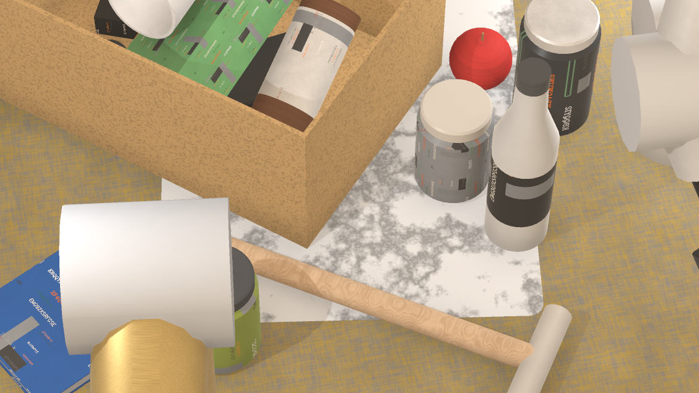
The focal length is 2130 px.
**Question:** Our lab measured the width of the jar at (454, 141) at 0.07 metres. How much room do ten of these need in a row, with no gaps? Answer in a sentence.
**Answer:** Going by the figure you gave, it's 0.7 metres.

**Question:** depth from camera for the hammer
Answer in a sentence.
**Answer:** In camera coordinates, the hammer has a depth of 1.89 metres.

